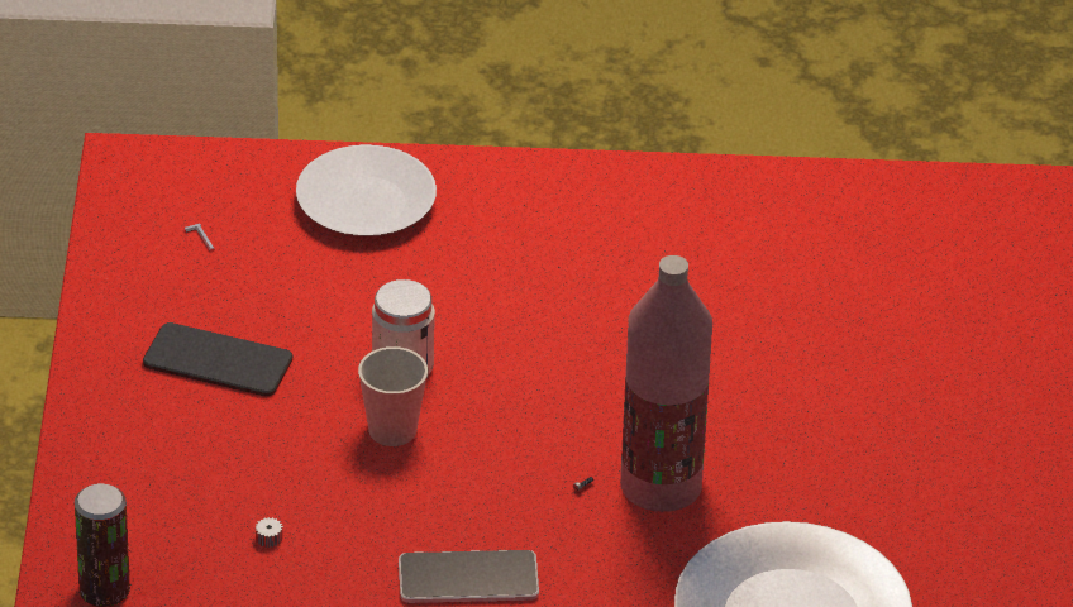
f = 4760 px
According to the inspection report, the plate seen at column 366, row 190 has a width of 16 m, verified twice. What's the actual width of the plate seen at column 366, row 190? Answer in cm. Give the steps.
16 m can't be right, so I'll go by the picture.
Distance ≈ 542.0 cm
Edge pixels: (296, 190), (435, 190)
Size in the image = 435 - 296 = 139 px
Real size = distance × size in the image / focal length = 542.0 × 139 / 4760 = 15.8 cm
